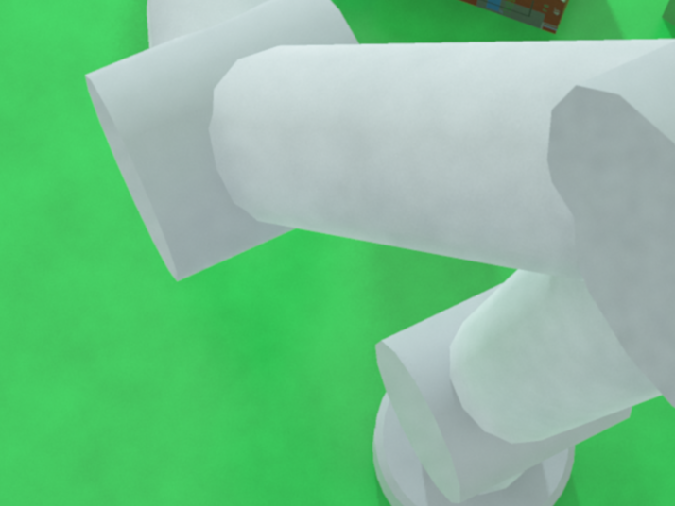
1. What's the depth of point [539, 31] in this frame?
824 mm
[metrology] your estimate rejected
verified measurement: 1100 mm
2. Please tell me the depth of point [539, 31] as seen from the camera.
1100 mm
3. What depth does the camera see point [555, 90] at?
416 mm
